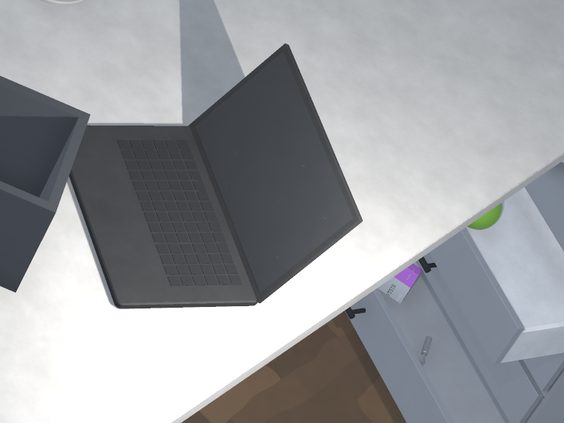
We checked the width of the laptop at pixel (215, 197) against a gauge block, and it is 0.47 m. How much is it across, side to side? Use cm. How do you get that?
Real span ≈ 47.0 cm (as stated)
No estimate is needed, so the answer is 47.0 cm.
